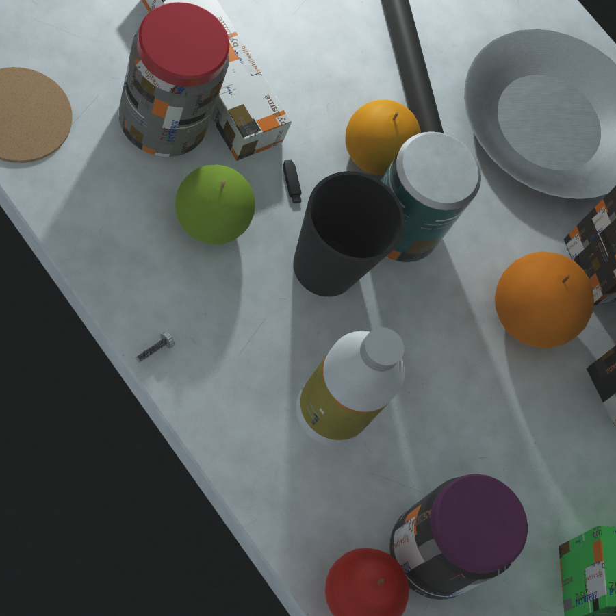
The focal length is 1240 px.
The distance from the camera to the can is 101.5 cm.
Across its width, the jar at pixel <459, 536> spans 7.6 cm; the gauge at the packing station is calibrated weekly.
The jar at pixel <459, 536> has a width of 7.6 cm.
